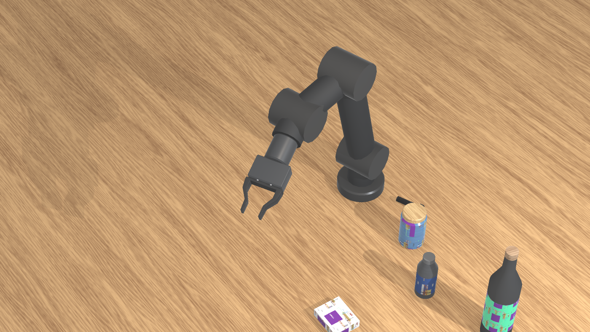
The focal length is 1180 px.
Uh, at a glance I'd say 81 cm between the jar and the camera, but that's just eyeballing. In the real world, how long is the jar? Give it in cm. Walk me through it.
Depth ≈ 301.5 cm
Edges: (410, 249), (415, 202)
Size in the image = sqrt((415 - 410)^2 + (249 - 202)^2) = 47 px
Physical size = depth * size in the image / focal length = 301.5 * 47 / 1180 = 12.0 cm
